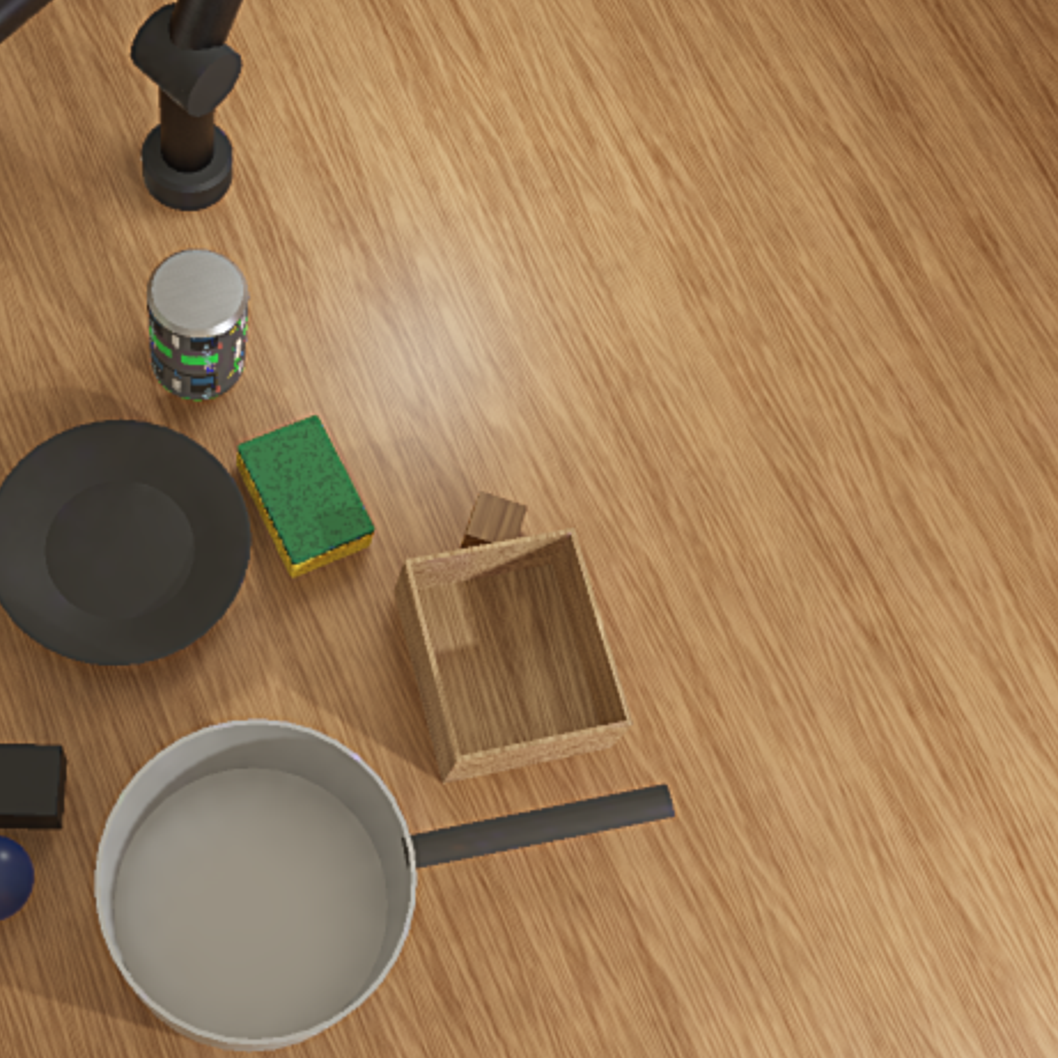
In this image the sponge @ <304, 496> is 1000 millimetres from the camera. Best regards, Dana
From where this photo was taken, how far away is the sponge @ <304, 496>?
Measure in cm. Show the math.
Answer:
Distance = 100.0 cm (from the question)
Answer: 100.0 cm
